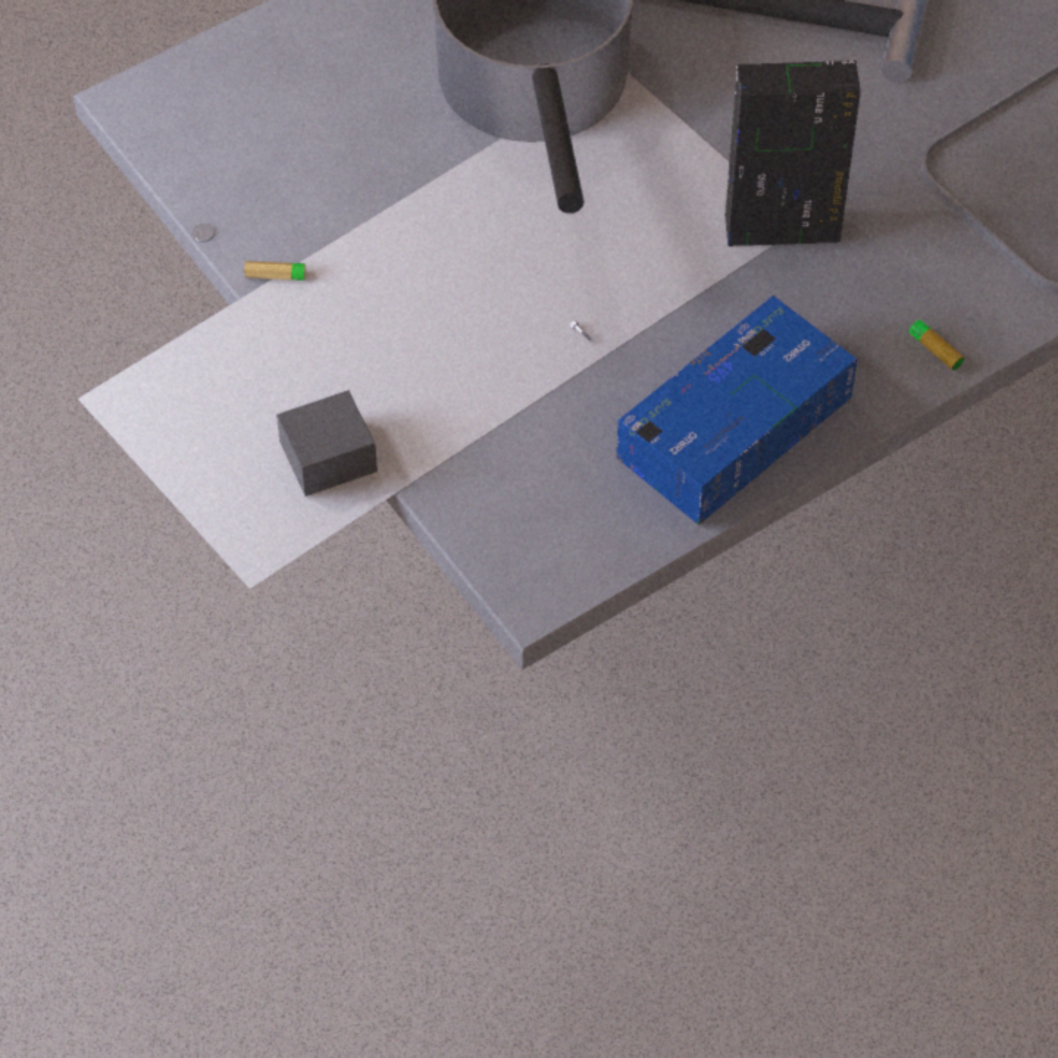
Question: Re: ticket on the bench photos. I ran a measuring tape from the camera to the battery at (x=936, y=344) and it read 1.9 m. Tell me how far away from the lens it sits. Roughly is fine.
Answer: 1.9 m

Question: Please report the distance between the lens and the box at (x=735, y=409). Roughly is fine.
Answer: about 1.8 m

